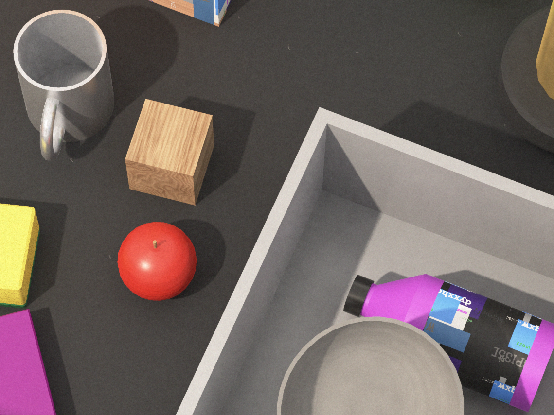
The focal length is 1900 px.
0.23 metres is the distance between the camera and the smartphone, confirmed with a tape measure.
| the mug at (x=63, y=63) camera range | 1.5 metres. |
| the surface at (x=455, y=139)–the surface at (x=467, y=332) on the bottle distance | 0.2 metres. |
